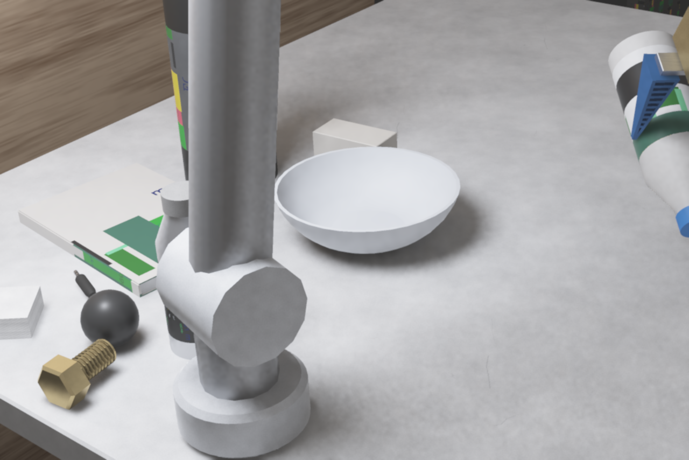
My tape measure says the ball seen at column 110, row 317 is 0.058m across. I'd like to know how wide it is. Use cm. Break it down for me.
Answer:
Physical span ≈ 5.8 cm (your figure)
So the width is 5.8 cm.
